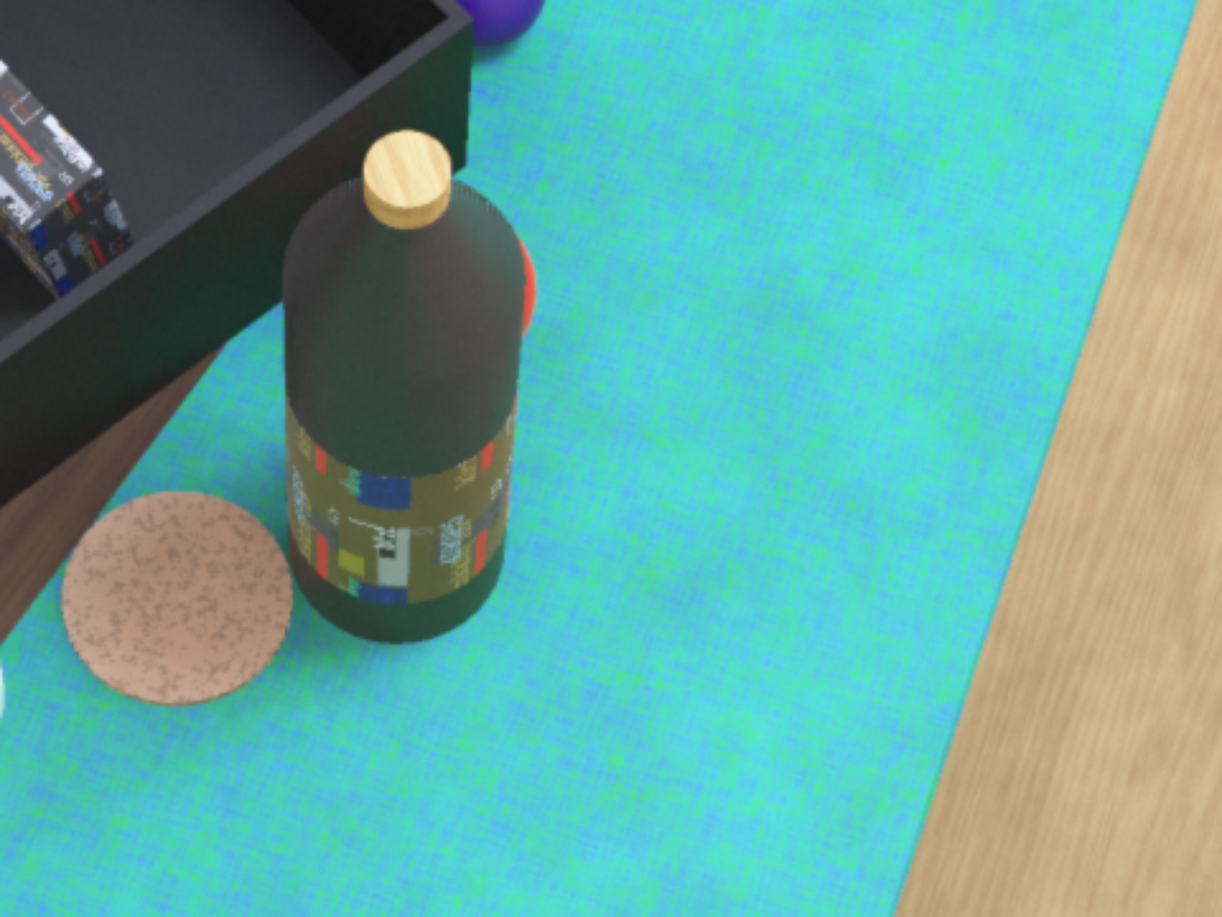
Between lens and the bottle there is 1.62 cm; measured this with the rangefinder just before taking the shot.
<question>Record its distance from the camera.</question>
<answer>1.62 cm can't be right. It looks like about 1.62 m.</answer>
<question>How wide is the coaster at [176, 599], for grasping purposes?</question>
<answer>0.09 m</answer>
